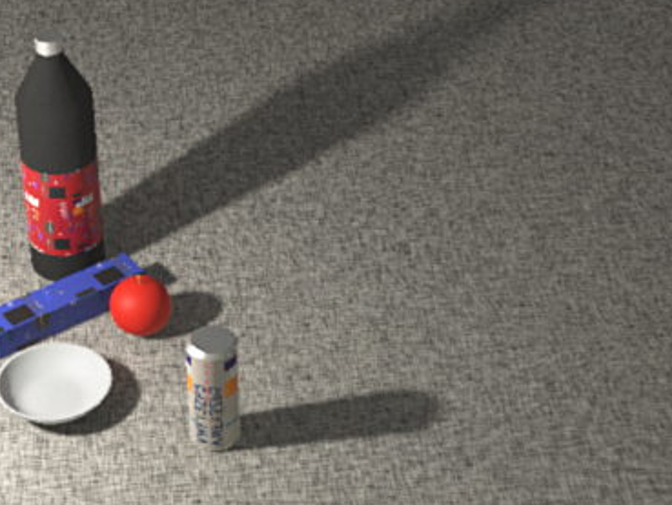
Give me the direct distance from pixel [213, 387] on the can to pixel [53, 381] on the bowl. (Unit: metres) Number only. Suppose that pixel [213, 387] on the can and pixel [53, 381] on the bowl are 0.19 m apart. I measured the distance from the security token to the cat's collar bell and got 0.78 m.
0.19
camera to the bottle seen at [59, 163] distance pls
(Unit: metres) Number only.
1.79
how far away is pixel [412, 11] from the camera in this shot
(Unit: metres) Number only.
2.29
